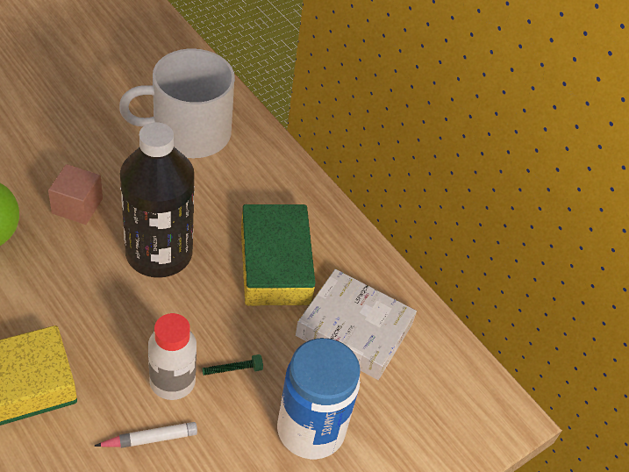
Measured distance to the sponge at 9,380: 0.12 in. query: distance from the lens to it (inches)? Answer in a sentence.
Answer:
Roughly 32.9 in. The 0.12 in figure must have the wrong number or unit.
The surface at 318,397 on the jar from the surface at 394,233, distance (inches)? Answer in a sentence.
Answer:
The distance is about 35.7 in.
